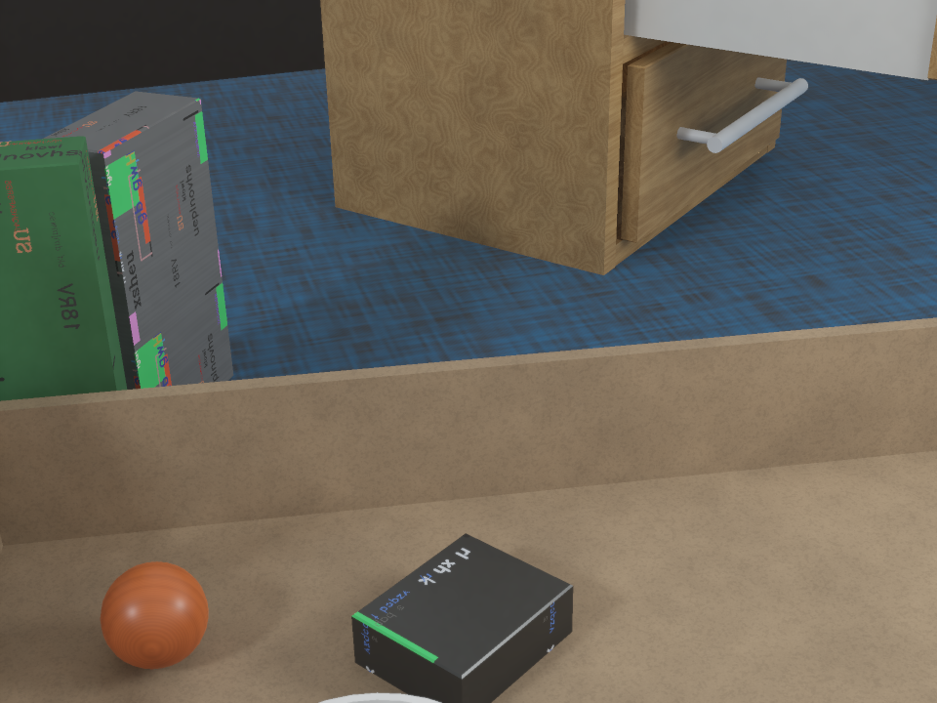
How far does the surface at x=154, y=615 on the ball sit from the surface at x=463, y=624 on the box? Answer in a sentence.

Between the surface at x=463, y=624 on the box and the surface at x=154, y=615 on the ball, the distance is 4.8 inches.

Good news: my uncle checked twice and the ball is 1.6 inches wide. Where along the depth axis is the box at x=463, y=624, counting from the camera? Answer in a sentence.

Along the camera's viewing axis, the box at x=463, y=624 is 20.2 inches out.

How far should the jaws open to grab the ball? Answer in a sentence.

For the ball, the width is 1.6 inches.

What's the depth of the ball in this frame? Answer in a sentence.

The z-distance from the camera to the ball is 20 inches.

